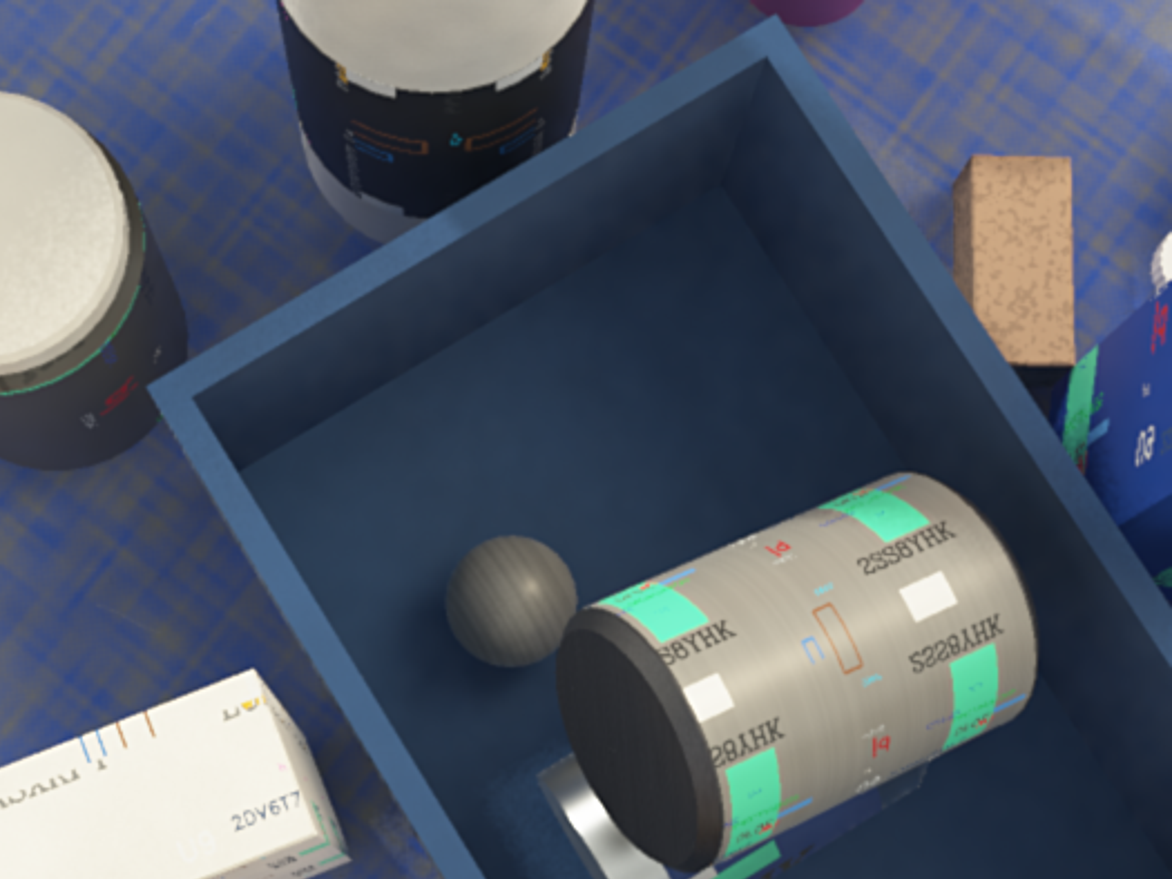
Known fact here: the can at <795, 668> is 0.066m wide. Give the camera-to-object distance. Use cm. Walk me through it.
Physical span = 6.6 cm (your figure)
Endpoints: (738, 542), (860, 791)
Span in the image = √((860 − 738)² + (791 − 542)²) = 277 px
Focal length ≈ 2460 px
Depth = focal length × physical span / span in the image = 2460 × 6.6 / 277 = 58.6 cm
